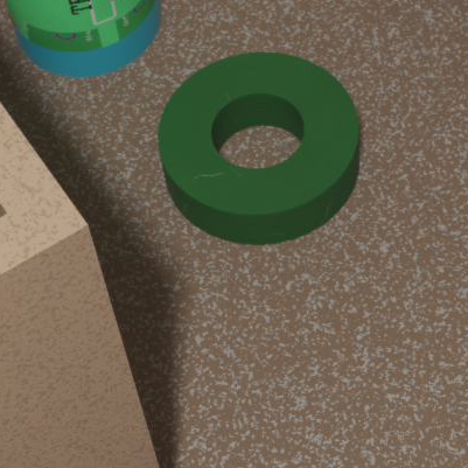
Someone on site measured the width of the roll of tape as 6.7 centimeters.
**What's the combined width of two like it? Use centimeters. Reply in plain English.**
That comes to 13.4 centimeters.

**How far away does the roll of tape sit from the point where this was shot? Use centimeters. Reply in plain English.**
The camera sees the roll of tape at a depth of 52.9 centimeters.

